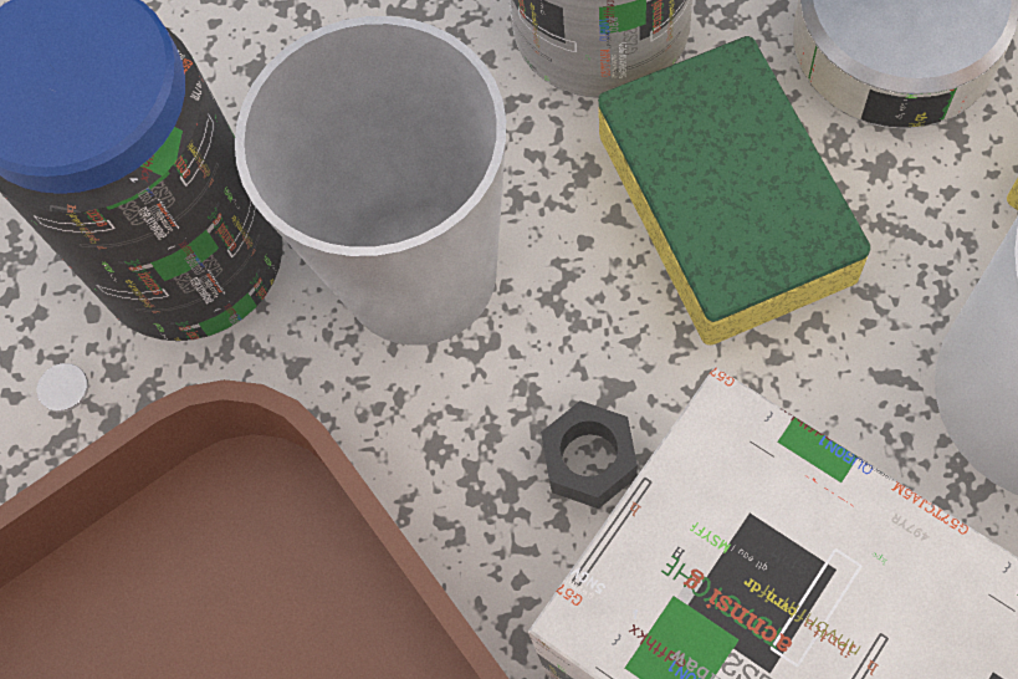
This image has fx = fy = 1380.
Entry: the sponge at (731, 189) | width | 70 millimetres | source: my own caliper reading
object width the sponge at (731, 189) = 70 millimetres
